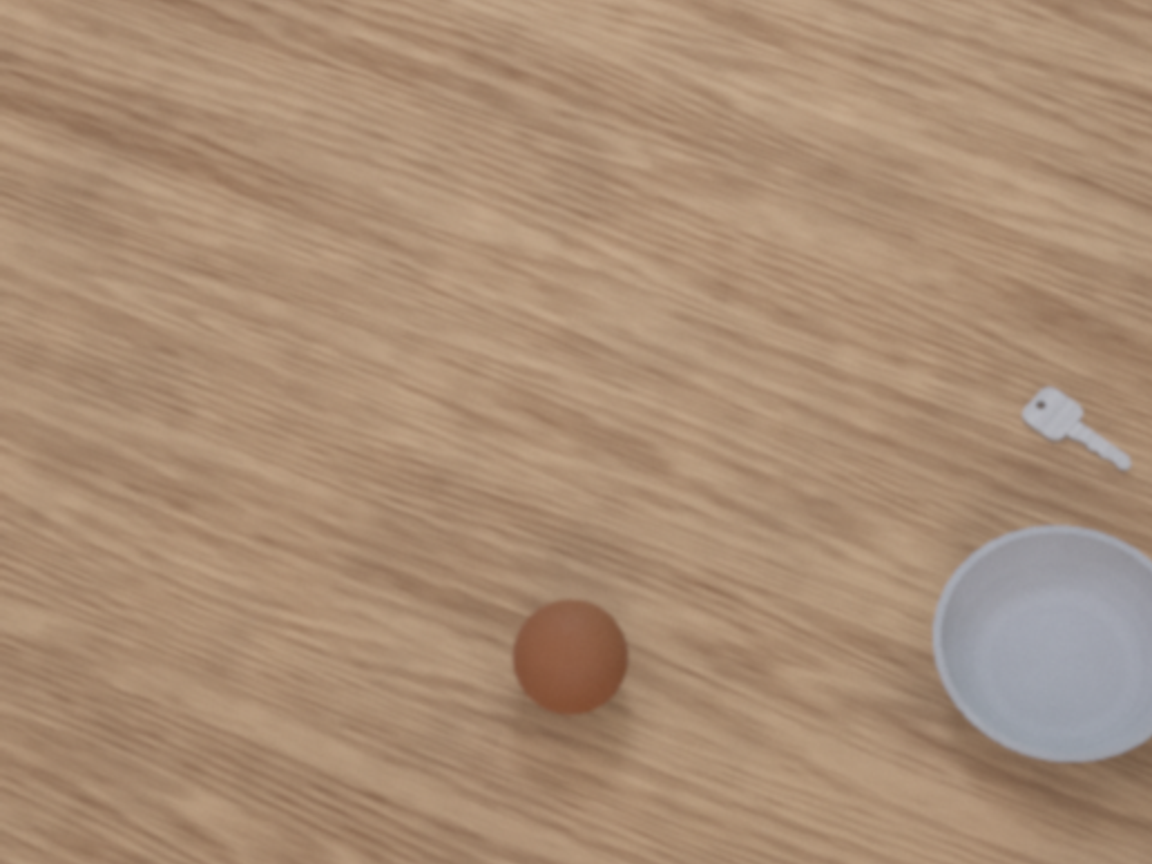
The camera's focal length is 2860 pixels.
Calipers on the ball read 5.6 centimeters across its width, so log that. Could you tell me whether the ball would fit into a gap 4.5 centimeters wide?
No.
